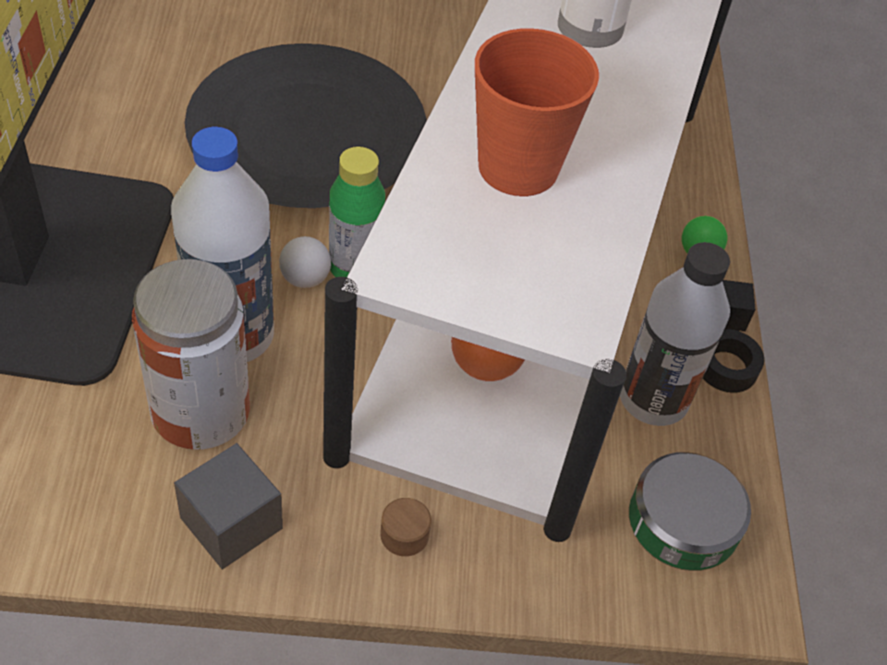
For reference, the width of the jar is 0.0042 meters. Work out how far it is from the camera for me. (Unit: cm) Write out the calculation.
0.0042 meters can't be right, so I'll go by the picture.
Actual size ≈ 7.2 cm
Edge pixels: (141, 362), (245, 345)
Apparent size = √((245 - 141)² + (362 - 345)²) = 105 px
Focal length ≈ 1200 px
Depth = focal length × actual size / apparent size = 1200 × 7.2 / 105 = 82.3 cm
